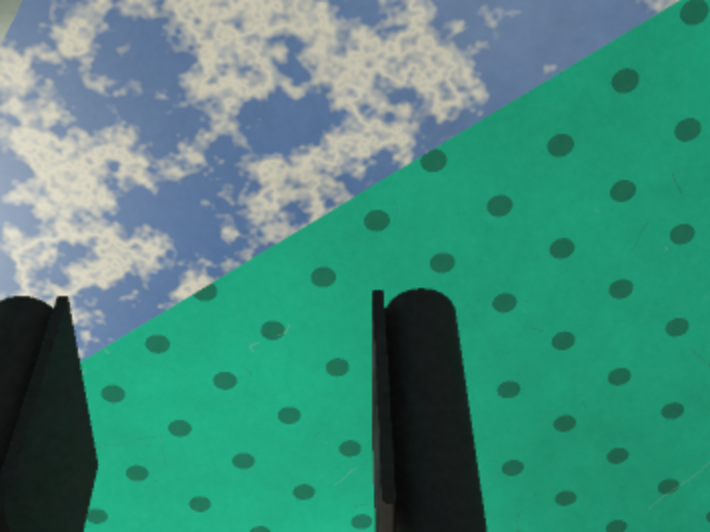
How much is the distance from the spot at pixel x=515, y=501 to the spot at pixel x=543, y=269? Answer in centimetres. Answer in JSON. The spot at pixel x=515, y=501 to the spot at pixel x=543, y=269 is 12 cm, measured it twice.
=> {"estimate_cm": 12}
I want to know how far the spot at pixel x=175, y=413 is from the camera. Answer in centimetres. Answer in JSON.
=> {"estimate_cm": 46.2}
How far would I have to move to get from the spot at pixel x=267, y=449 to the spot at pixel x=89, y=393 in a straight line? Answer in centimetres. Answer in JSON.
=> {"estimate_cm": 7.4}
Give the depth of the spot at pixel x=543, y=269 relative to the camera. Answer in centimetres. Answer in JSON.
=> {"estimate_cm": 43.1}
